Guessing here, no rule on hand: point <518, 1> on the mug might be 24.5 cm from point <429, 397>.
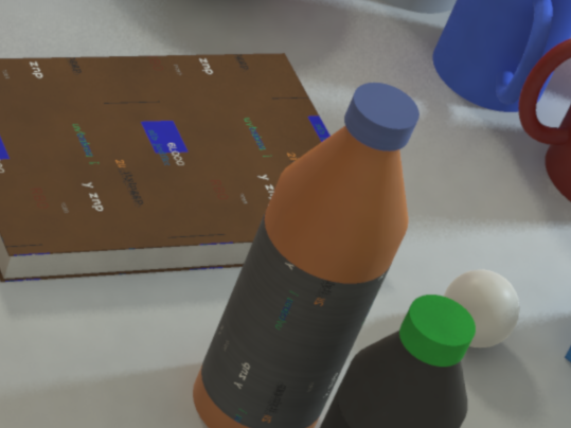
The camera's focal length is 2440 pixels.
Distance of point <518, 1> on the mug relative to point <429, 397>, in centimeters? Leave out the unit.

38

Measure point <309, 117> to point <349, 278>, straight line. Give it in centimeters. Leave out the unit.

25.7

